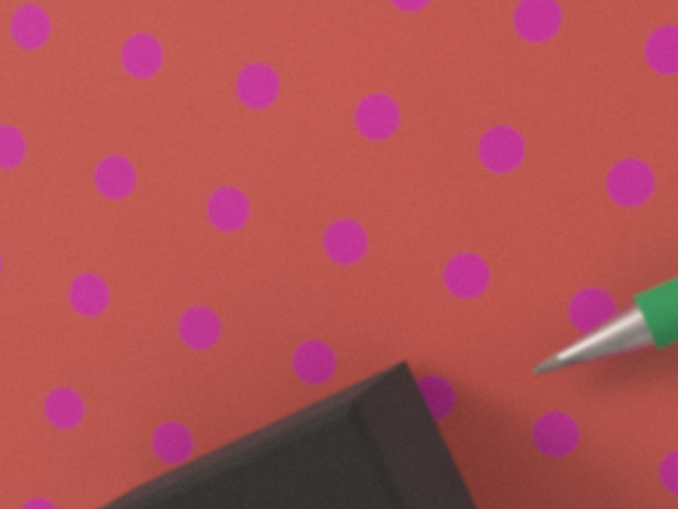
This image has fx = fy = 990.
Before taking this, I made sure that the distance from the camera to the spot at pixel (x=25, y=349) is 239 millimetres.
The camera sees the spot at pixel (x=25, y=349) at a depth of 239 millimetres.
